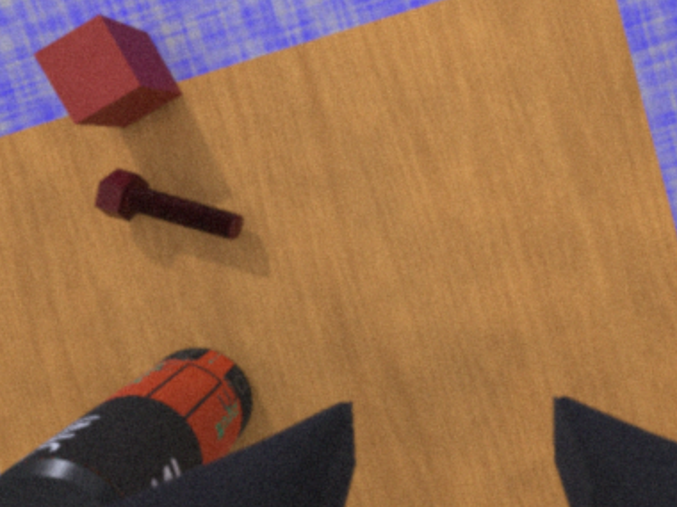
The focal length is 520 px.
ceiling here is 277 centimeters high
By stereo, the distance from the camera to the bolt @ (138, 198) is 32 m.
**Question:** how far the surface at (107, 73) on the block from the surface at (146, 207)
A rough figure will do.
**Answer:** 7 centimeters.

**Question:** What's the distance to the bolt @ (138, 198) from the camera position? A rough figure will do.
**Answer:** 32 m can't be right. It looks like about 32 centimeters.

